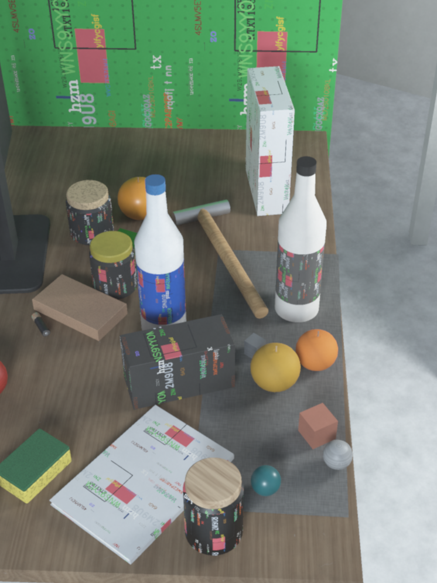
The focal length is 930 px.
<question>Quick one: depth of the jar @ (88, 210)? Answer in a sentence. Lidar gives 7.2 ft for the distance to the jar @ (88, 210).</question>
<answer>That's 7.2 ft.</answer>
